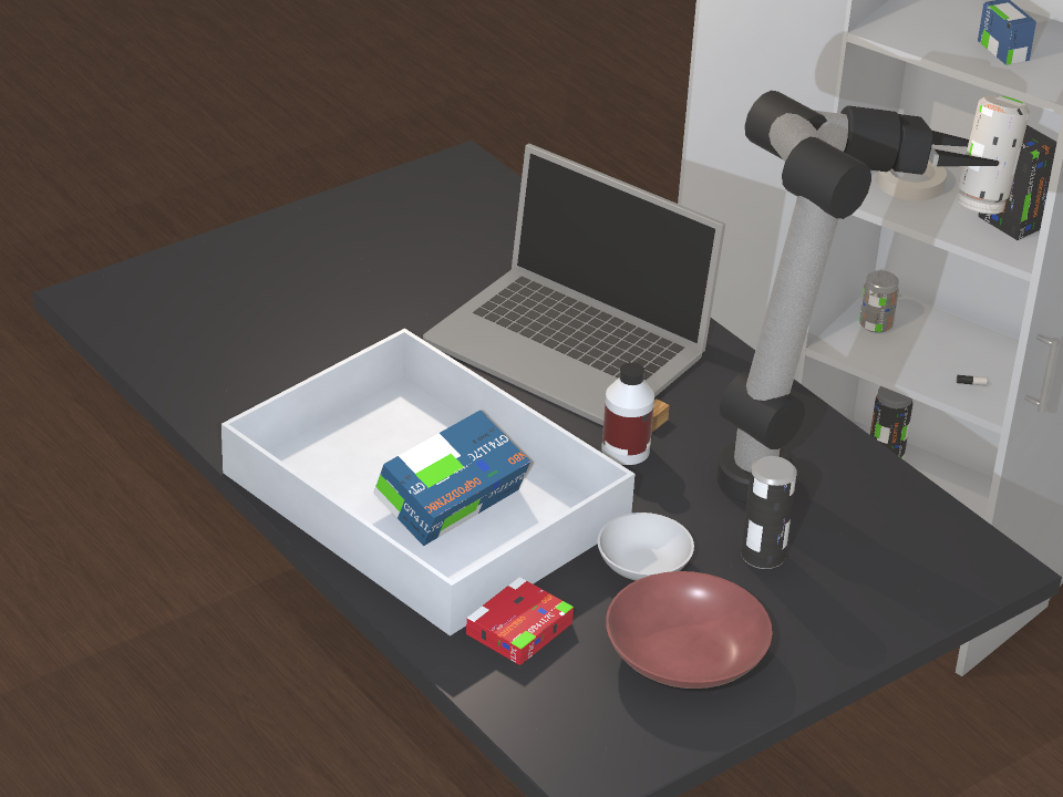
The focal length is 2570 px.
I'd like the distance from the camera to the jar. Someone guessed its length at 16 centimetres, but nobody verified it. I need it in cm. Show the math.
Real size ≈ 14.4 cm
Edge pixels: (977, 212), (1006, 98)
Size in the image = √((1006 − 977)² + (212 − 98)²) = 118 px
Depth = focal length × real size ÷ size in the image = 2570 × 14.4 ÷ 118 = 313.6 cm
